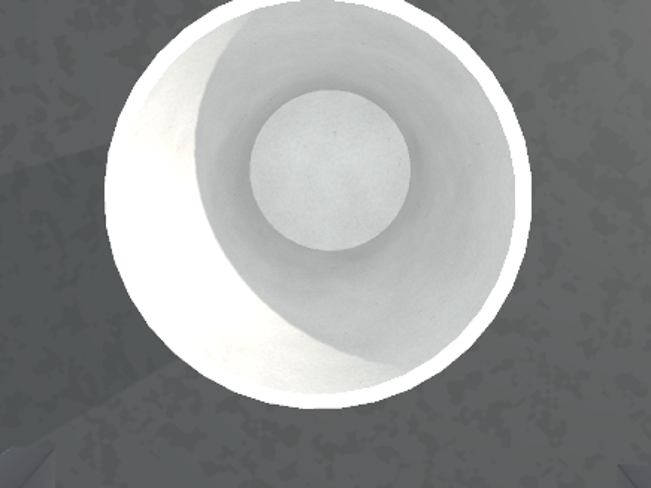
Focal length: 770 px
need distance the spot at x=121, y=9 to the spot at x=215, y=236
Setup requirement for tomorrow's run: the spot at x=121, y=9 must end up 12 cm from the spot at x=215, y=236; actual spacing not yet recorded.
9.3 cm or so.

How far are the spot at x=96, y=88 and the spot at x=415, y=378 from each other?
It's about 15.4 cm.

